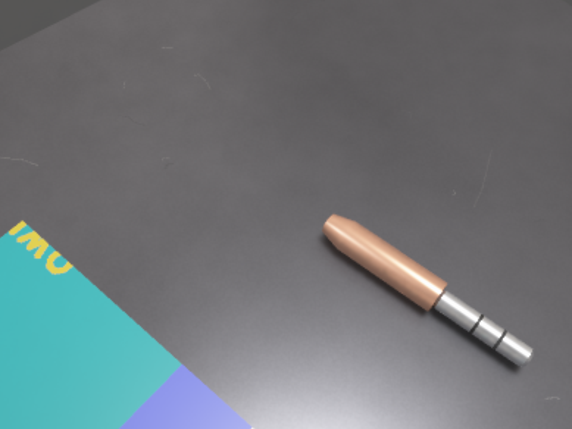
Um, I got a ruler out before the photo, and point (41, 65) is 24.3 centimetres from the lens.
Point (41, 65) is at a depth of 24.3 centimetres.
